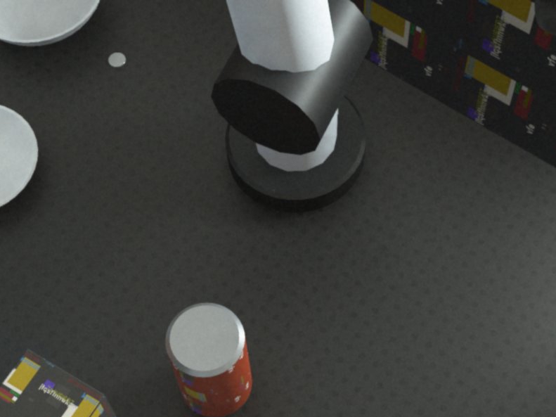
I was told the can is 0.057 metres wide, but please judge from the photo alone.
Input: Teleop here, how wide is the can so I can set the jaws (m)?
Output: around 0.063 metres
